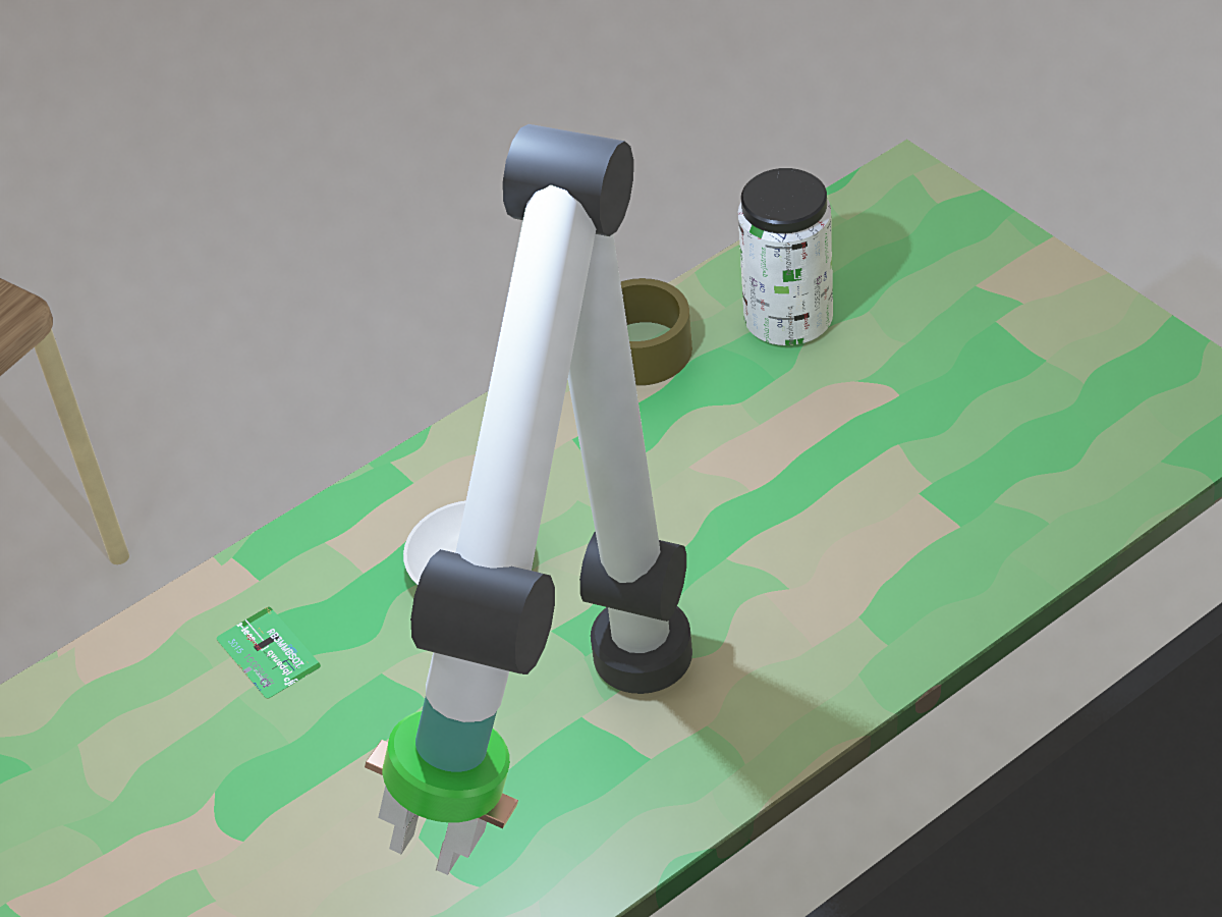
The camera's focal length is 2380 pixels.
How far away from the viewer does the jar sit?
About 2.12 m.
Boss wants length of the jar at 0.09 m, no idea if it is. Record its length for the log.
About 0.16 m.
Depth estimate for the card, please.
About 2 m.
